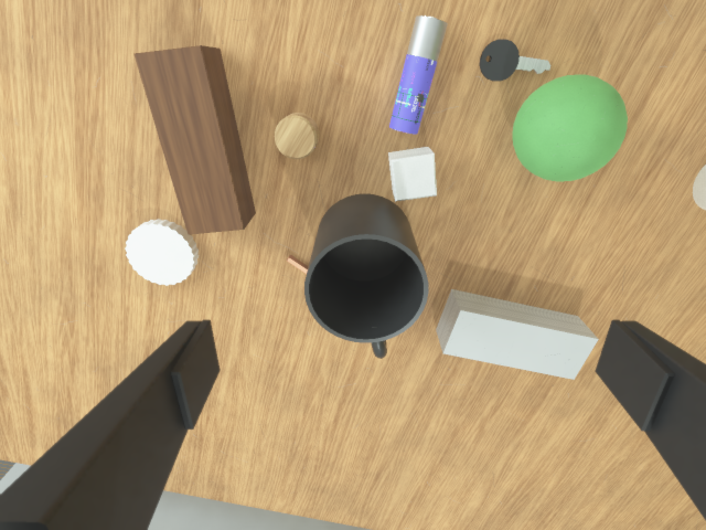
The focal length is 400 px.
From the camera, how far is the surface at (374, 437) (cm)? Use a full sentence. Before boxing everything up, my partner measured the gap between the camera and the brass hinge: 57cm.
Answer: In camera coordinates, the surface at (374, 437) has a depth of 44cm.
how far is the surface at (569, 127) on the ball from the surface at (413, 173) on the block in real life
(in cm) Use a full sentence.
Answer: Going straight from the surface at (413, 173) on the block to the surface at (569, 127) on the ball covers 10cm.
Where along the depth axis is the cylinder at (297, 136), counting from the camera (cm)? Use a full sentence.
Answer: The depth of the cylinder at (297, 136) is 28cm.
